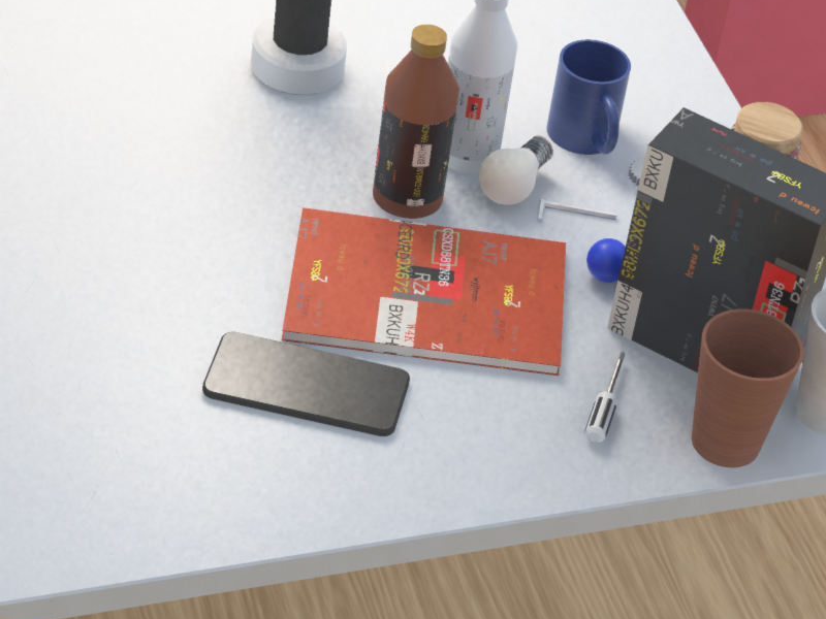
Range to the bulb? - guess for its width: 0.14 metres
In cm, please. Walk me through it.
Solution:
True size ≈ 4.5 cm
Edges: (492, 153), (535, 179)
Apparent size = √((535 − 492)² + (179 − 153)²) = 50 px
Focal length ≈ 2410 px
Distance from the camera = focal length × true size / apparent size = 2410 × 4.5 / 50 = 216.9 cm
